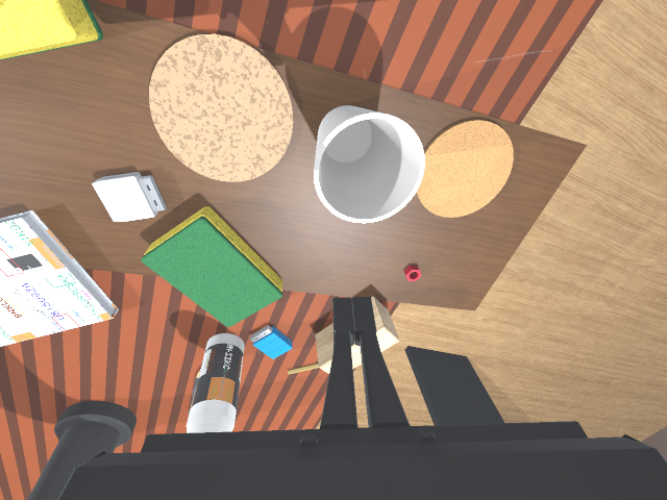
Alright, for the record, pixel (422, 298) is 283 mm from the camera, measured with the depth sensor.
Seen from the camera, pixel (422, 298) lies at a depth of 283 mm.
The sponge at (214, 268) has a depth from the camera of 212 mm.
